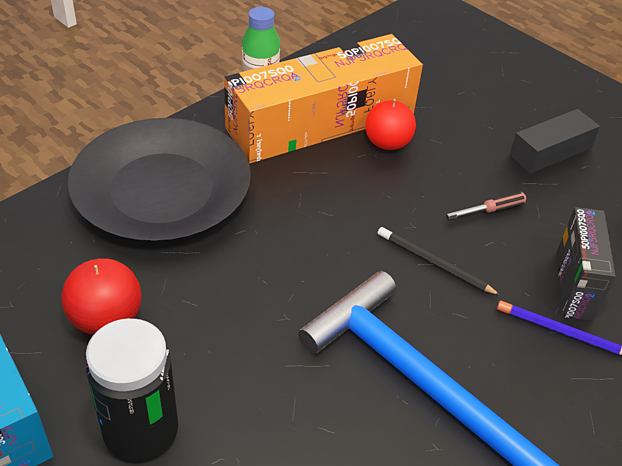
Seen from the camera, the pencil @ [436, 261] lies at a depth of 0.857 m.
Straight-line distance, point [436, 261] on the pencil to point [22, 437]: 0.439 m.
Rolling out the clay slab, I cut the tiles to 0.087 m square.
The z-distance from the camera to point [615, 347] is 0.79 m.
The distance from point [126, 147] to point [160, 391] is 0.4 m.
